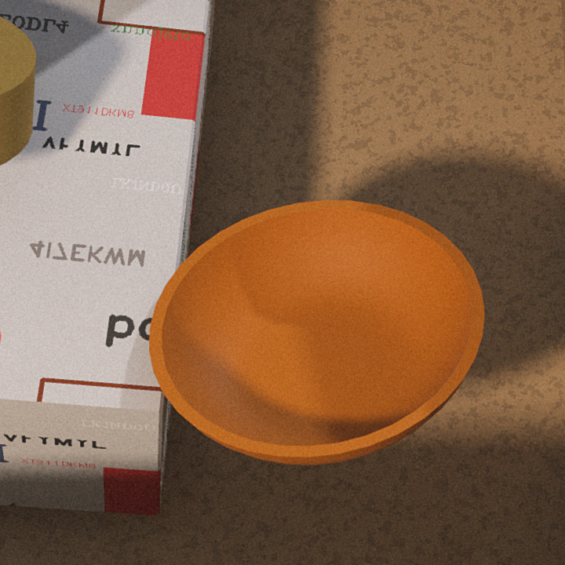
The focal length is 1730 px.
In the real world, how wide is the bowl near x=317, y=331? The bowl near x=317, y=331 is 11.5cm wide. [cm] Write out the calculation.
Actual size = 11.5 cm (as stated)
No estimate is needed, so the answer is 11.5 cm.
